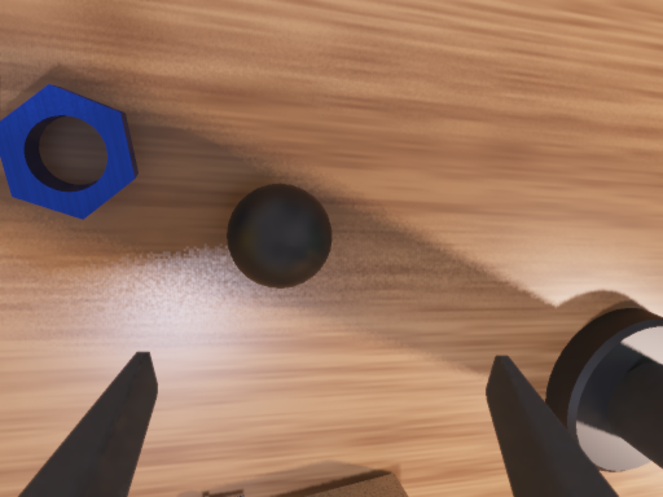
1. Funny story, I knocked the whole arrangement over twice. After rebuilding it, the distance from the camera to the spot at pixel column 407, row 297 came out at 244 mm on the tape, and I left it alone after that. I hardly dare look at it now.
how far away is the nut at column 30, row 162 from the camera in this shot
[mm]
In camera coordinates, the nut at column 30, row 162 has a depth of 173 mm.
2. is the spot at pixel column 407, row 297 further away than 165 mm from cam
yes
